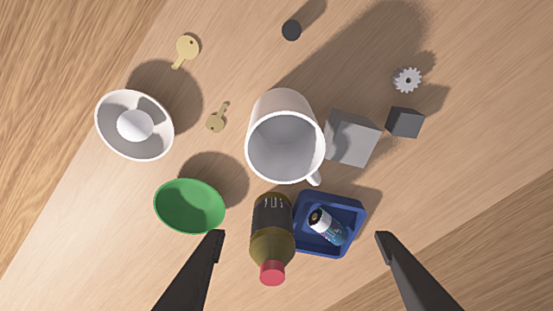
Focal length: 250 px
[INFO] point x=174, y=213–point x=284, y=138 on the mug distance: 0.21 m
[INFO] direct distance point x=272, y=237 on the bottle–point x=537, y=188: 1.9 m
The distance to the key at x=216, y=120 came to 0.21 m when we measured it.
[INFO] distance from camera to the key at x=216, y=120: 0.21 m
